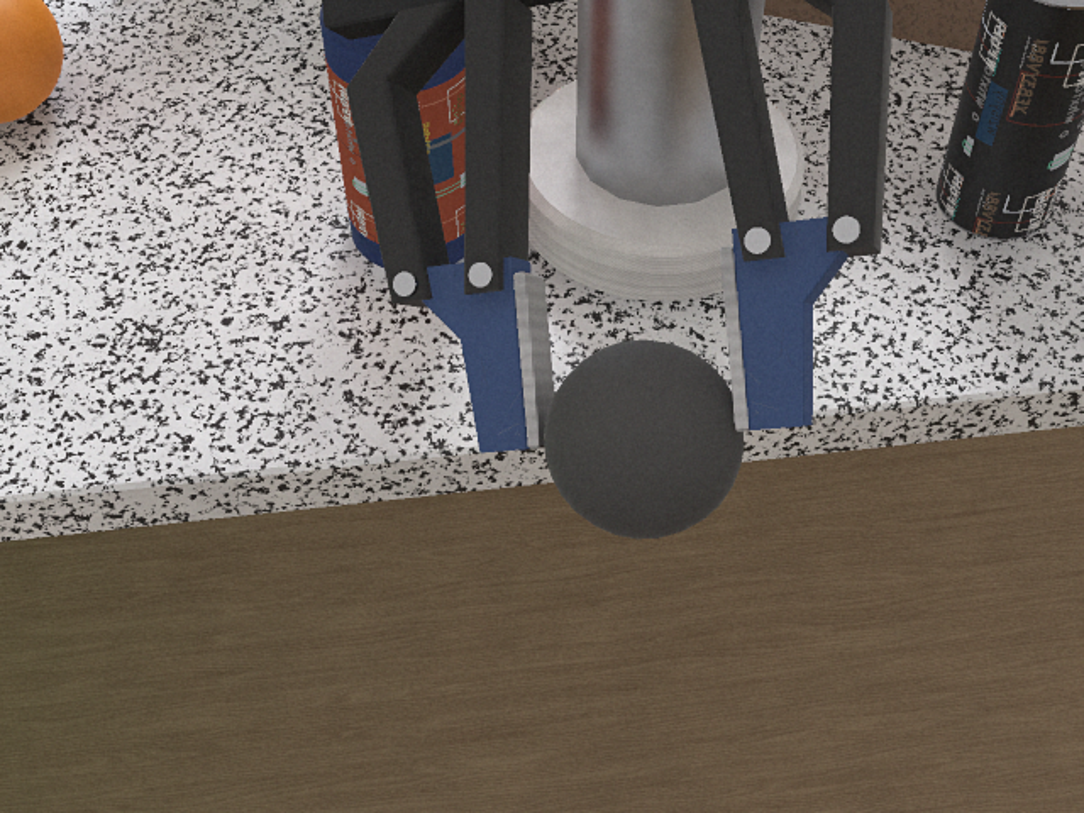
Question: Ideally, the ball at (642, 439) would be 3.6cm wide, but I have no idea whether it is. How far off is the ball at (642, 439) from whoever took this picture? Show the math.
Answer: True span ≈ 3.3 cm
Edges: (550, 466), (732, 413)
Apparent span = √((732 - 550)² + (466 - 413)²) = 190 px
Focal length ≈ 1480 px
Depth = focal length × true span / apparent span = 1480 × 3.3 / 190 = 25.7 cm
